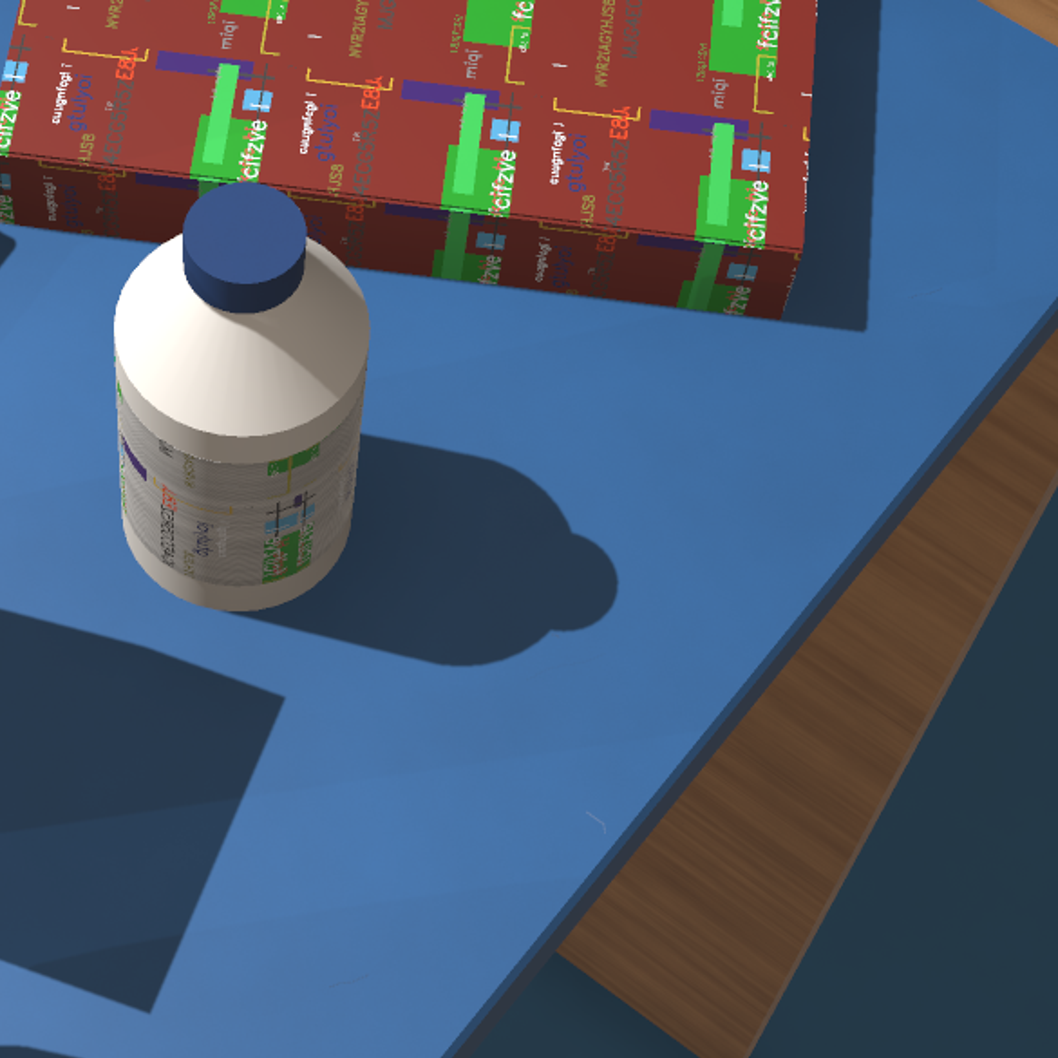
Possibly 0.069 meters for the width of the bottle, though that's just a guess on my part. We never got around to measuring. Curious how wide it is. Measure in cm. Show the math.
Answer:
Distance ≈ 71.8 cm
Edges: (116, 396), (362, 396)
Apparent span = 362 − 116 = 246 px
Focal length ≈ 2820 px
Physical span = distance × apparent span / focal length = 71.8 × 246 / 2820 = 6.3 cm
